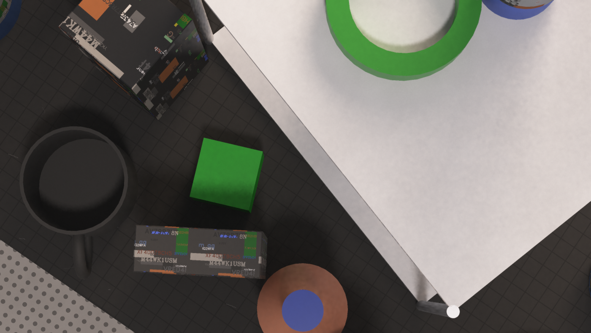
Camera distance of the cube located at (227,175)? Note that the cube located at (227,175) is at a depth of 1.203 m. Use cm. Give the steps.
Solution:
Depth = 120.3 cm (as stated)
No estimate is needed, so the answer is 120.3 cm.
